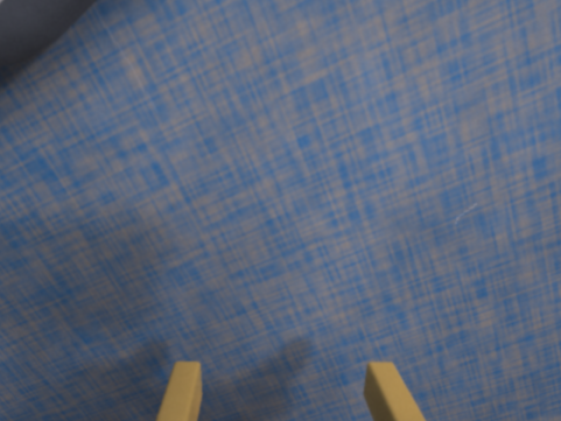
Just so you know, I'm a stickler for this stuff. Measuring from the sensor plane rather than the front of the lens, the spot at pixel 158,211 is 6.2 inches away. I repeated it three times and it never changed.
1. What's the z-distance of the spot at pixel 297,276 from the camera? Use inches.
6.8 inches
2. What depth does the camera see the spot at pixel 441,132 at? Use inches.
6.1 inches
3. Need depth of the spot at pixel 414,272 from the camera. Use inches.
6.9 inches
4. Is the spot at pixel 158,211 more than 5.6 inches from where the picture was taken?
Yes
